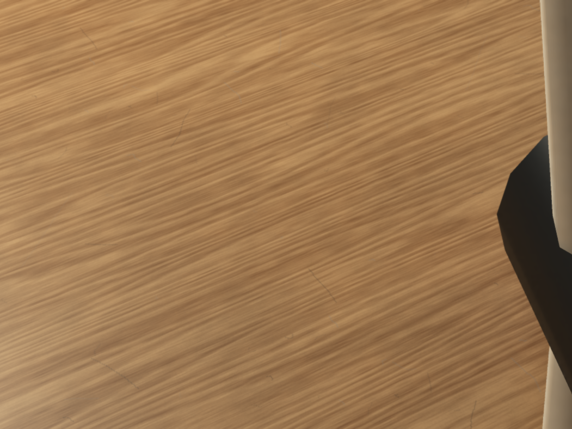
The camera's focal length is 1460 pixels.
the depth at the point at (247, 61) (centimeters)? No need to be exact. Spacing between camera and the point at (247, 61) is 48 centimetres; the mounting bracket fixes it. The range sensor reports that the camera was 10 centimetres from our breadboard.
48 centimetres

